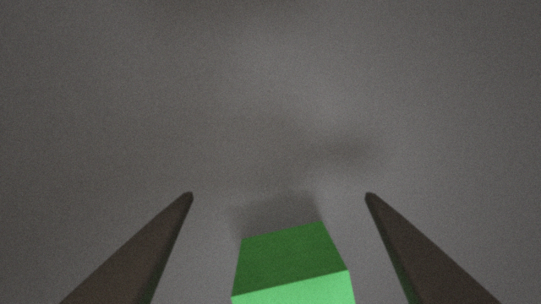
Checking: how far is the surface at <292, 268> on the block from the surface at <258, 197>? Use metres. About 0.044 meters
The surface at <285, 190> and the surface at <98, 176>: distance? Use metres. About 0.099 meters
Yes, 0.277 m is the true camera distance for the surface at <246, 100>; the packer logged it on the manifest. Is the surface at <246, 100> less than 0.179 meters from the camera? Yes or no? No
